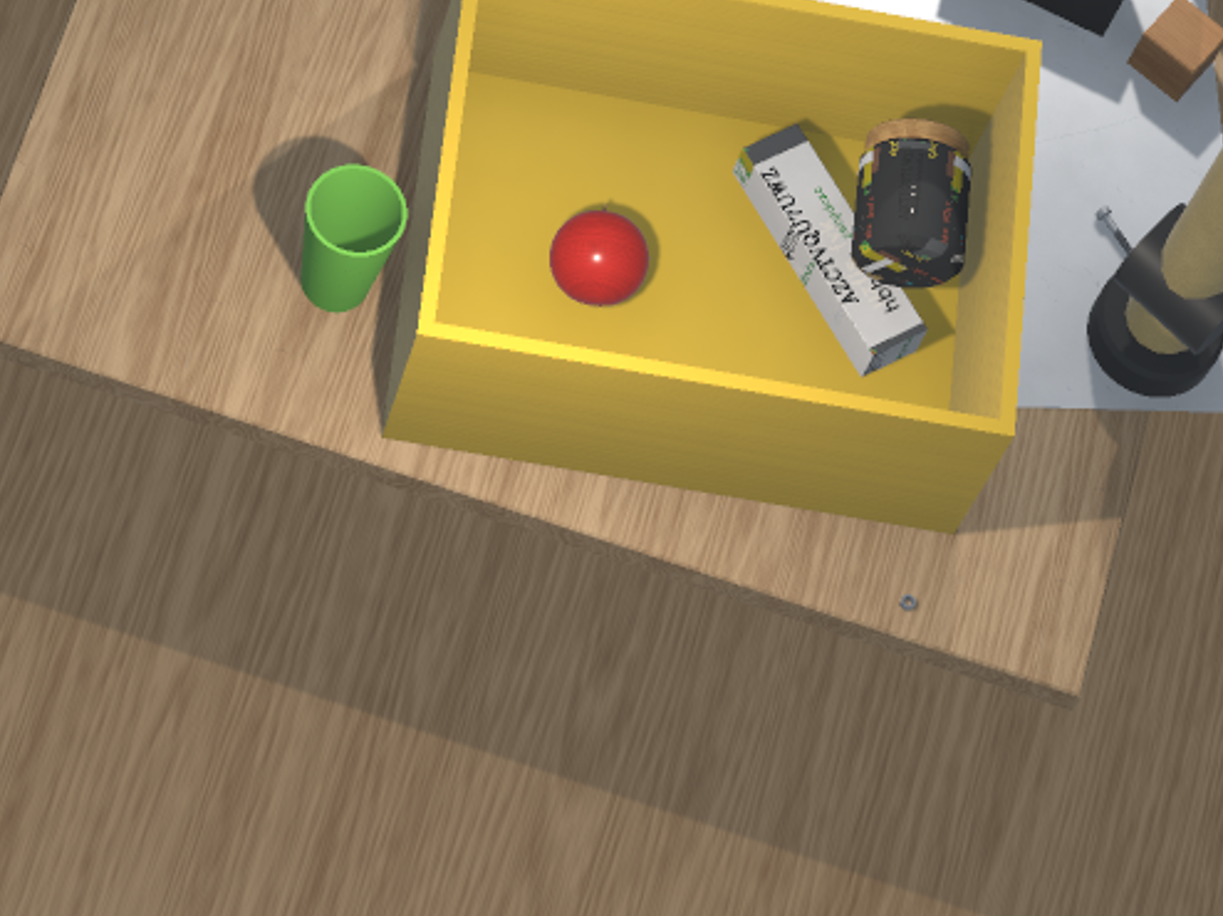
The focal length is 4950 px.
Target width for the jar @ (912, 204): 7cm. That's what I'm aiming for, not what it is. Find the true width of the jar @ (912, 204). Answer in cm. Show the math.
Distance from the camera ≈ 339.9 cm
Edges: (858, 198), (966, 207)
Span in the image = sqrt((966 - 858)^2 + (207 - 198)^2) = 108 px
Real span = distance from the camera * span in the image / focal length = 339.9 * 108 / 4950 = 7.4 cm
